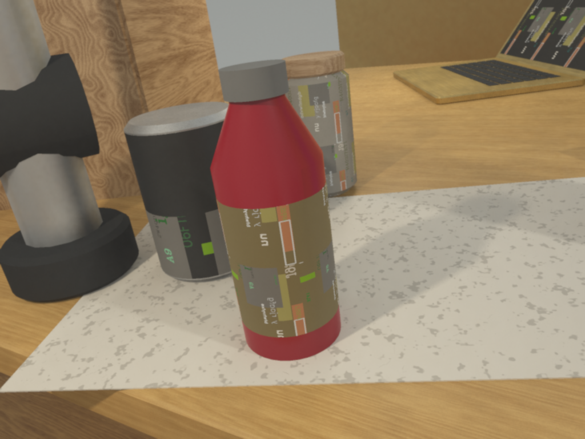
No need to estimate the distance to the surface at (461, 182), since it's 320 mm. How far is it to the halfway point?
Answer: 160 mm
